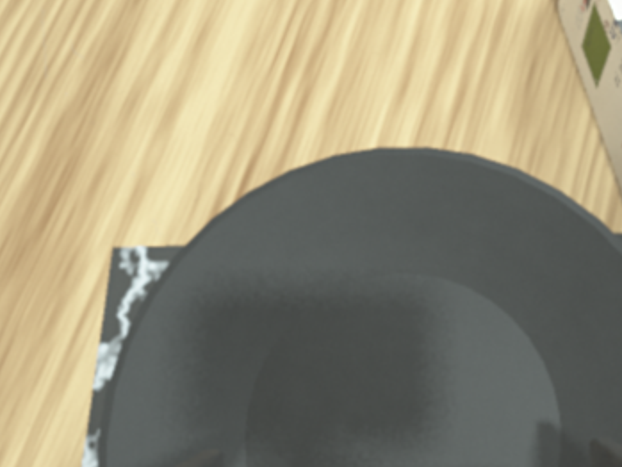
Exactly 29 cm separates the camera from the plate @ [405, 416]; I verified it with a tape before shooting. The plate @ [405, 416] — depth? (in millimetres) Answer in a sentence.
The plate @ [405, 416] sits 290 mm from the camera.
